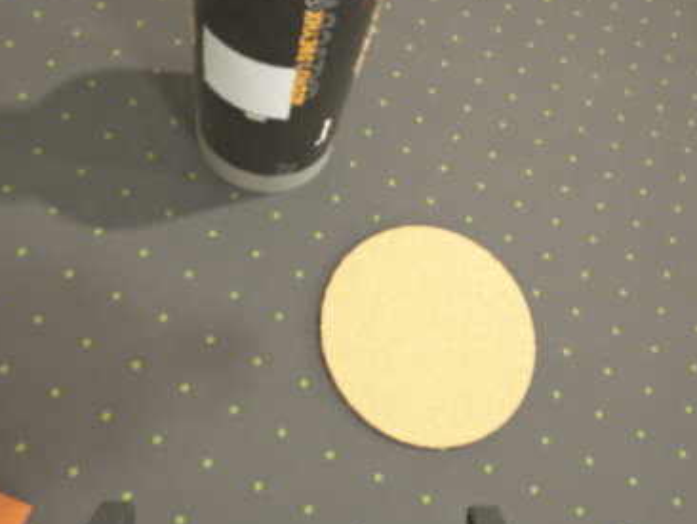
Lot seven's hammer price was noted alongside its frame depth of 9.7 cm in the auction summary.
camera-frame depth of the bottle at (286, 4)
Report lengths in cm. About 15.8 cm.
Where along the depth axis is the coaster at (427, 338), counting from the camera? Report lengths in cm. About 24.9 cm.
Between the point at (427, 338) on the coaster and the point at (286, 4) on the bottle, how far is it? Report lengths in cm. About 14.5 cm.
